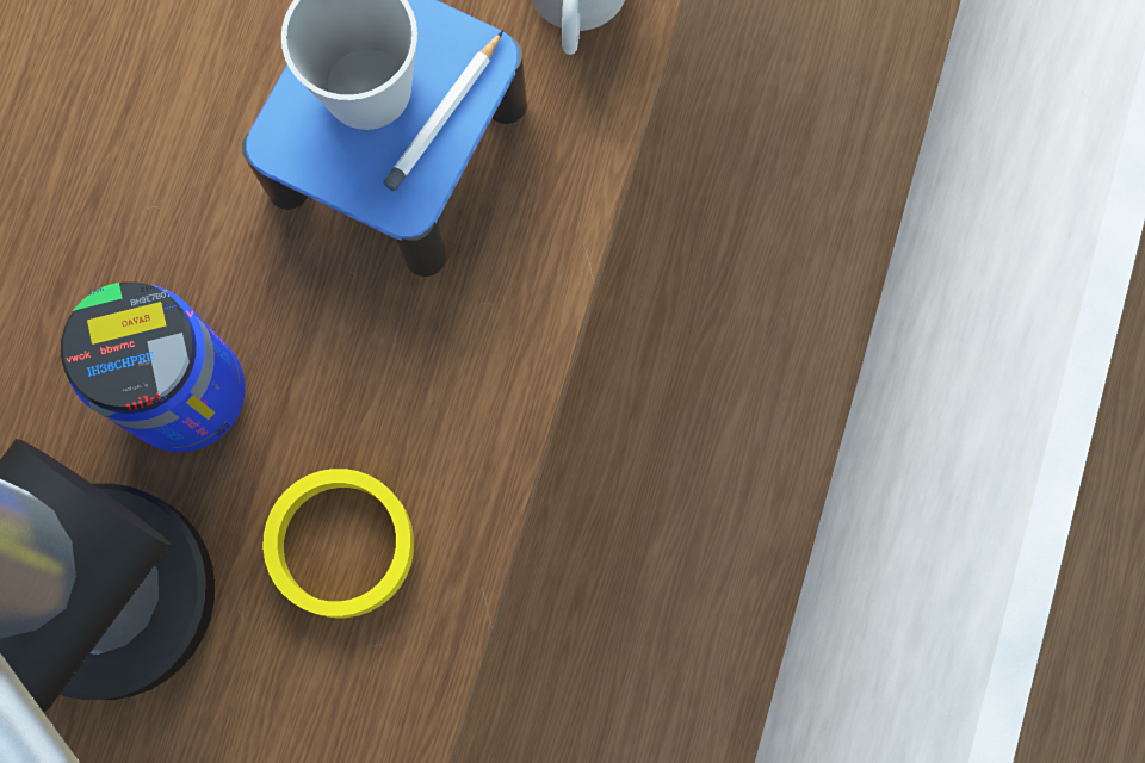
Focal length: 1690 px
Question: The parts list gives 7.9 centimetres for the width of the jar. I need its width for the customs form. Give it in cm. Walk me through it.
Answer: True size ≈ 7.9 cm (as stated)
Answer: 7.9 cm
